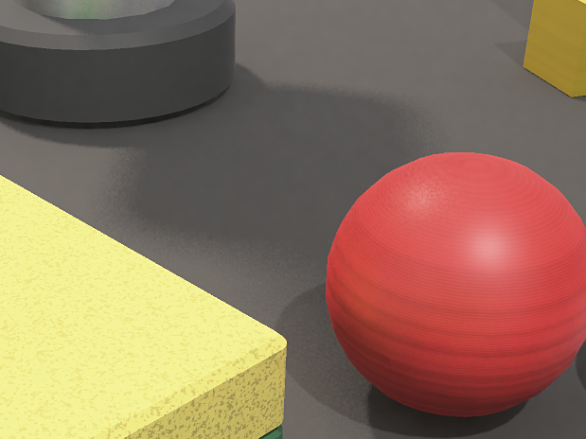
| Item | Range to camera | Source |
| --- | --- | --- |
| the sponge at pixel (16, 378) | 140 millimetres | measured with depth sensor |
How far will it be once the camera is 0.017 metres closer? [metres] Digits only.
0.123
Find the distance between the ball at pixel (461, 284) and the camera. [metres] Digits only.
0.148
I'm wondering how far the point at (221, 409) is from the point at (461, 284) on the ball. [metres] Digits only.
0.038
